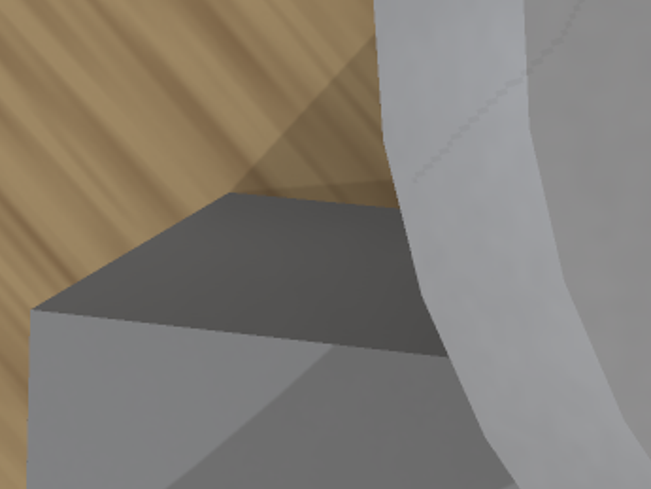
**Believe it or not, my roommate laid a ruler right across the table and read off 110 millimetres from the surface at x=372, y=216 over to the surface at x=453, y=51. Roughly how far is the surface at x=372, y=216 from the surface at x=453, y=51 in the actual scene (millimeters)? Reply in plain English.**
I get 110 millimetres.

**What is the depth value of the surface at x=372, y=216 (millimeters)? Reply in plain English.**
It's 138 millimetres away.

